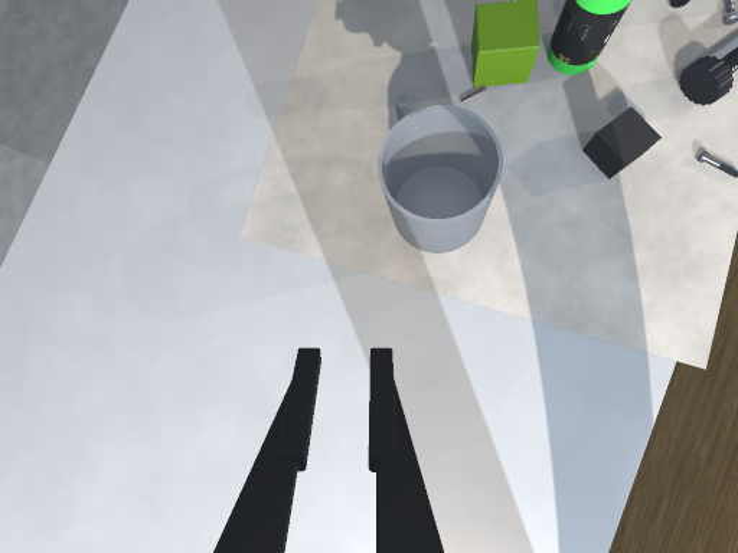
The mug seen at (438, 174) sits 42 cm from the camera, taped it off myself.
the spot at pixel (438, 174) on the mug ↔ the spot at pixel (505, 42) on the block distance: 12.2 cm
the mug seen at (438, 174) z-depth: 42 cm
